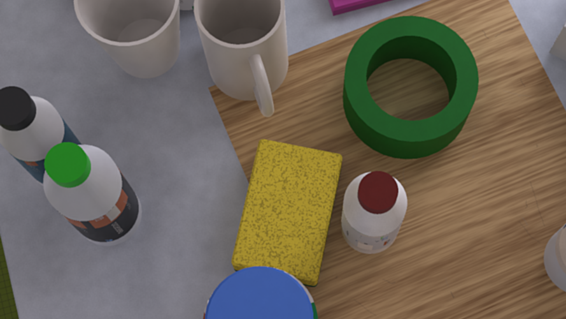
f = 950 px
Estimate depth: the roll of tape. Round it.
83 centimeters
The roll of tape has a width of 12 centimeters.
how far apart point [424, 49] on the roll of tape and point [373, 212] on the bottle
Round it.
20 centimeters
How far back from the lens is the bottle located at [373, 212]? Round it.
77 centimeters
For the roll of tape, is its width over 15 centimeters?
nope
